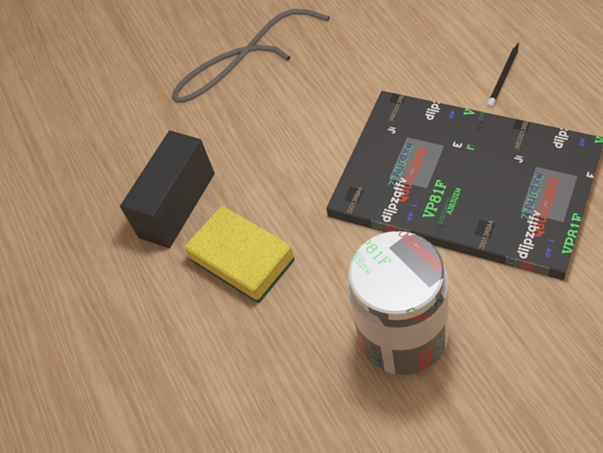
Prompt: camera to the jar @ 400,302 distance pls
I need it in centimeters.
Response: 66.3 cm

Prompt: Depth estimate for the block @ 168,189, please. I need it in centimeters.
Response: 84.1 cm

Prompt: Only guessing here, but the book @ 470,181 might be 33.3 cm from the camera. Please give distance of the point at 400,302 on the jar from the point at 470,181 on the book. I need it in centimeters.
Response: 23.3 cm

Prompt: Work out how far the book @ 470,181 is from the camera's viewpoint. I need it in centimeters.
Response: 84.7 cm

